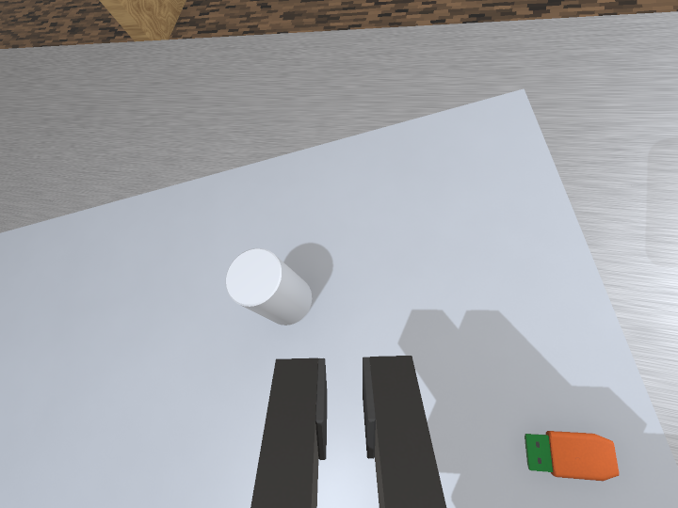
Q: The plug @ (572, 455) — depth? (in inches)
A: Approx. 6.5 inches.
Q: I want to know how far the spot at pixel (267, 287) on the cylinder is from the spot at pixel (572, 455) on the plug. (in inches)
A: Approx. 5.7 inches.
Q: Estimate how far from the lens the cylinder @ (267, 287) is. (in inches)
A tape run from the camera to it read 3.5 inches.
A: 3.5 inches.
